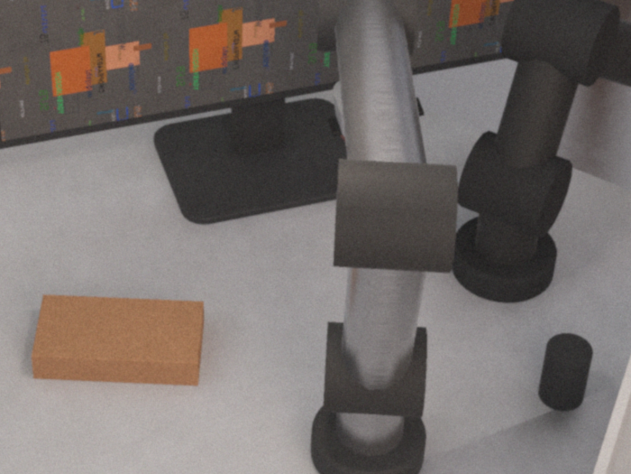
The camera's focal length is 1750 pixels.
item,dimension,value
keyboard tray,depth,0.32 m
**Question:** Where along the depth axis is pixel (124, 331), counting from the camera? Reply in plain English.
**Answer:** The z-distance from the camera to pixel (124, 331) is 1.73 m.

